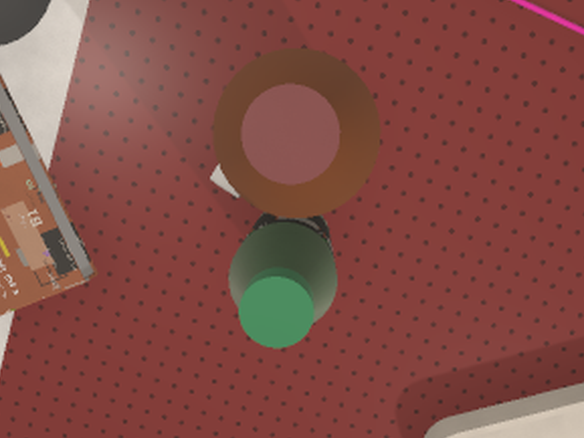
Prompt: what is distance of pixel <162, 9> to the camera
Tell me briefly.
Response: Pixel <162, 9> has a depth from the camera of 293 millimetres.

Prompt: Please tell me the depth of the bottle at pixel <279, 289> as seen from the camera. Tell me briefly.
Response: The camera sees the bottle at pixel <279, 289> at a depth of 180 millimetres.

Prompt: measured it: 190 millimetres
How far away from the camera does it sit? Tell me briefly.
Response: The z-distance from the camera to the bottle at pixel <279, 289> is 190 millimetres.

